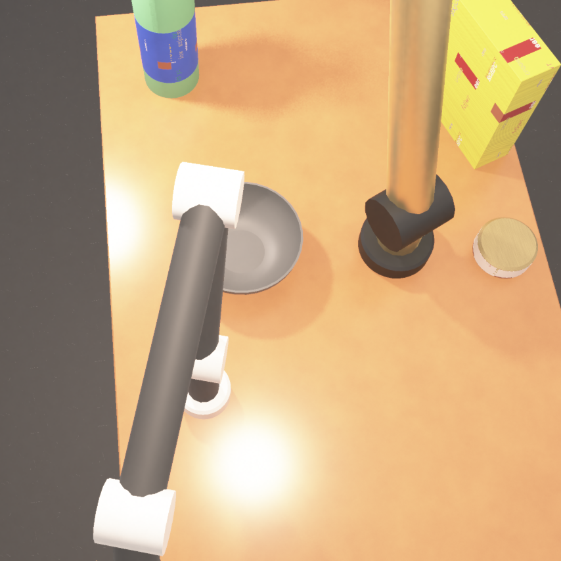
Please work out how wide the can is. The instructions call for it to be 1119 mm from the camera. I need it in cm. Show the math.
Distance ≈ 113.9 cm
Endpoints: (481, 228), (528, 266)
Size in pixels = √((528 - 481)² + (266 - 228)²) = 60 px
Focal length ≈ 810 px
True size = distance × size in pixels / focal length = 113.9 × 60 / 810 = 8.4 cm
